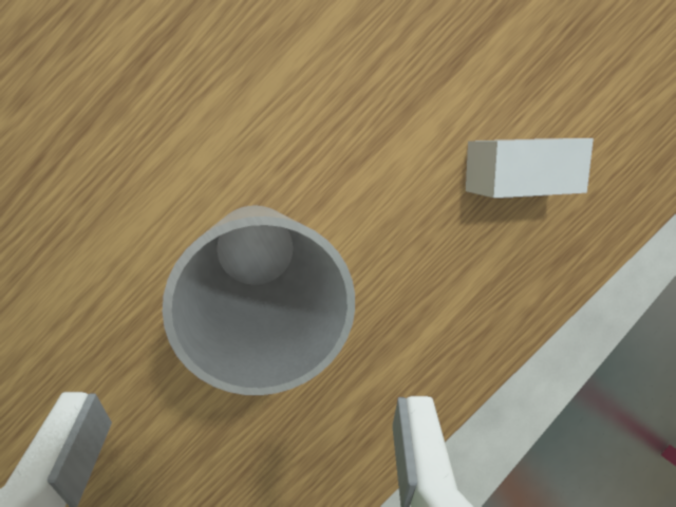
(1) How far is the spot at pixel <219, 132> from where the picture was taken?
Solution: 23.1 centimeters
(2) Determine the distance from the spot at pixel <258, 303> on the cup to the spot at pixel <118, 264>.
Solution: 7.8 centimeters
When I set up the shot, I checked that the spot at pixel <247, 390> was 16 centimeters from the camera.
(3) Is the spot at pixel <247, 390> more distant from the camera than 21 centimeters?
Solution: nope
